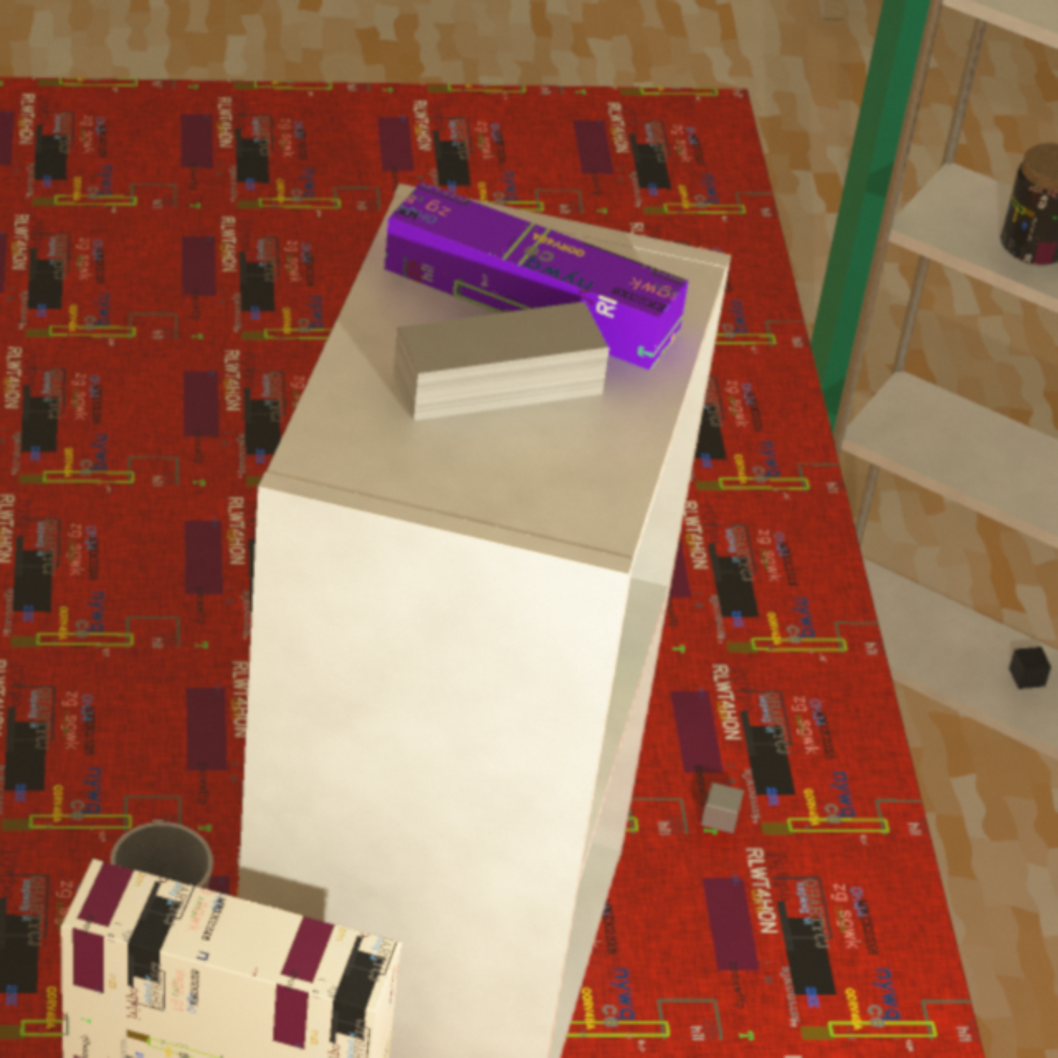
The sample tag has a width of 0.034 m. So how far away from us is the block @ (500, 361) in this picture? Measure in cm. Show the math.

Actual size ~ 5.4 cm
Opposite edges: (494, 315), (507, 407)
Size in the image = sqrt((507 - 494)**2 + (407 - 315)**2) = 93 px
Focal length ~ 3000 px
Depth = focal length * actual size / size in the image = 3000 * 5.4 / 93 = 174.2 cm
